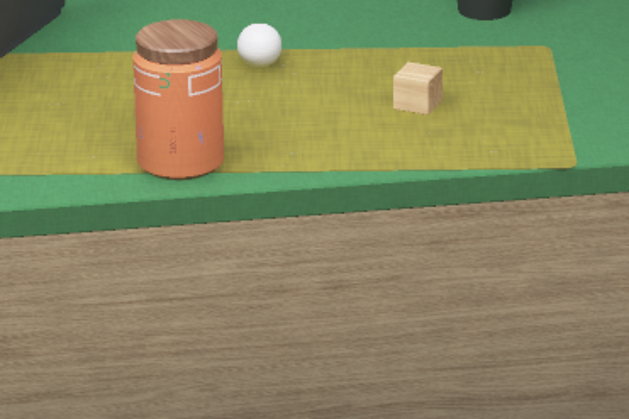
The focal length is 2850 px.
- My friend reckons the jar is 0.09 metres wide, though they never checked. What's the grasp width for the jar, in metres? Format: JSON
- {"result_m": 0.08}
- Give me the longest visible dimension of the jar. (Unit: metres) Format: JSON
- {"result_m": 0.14}
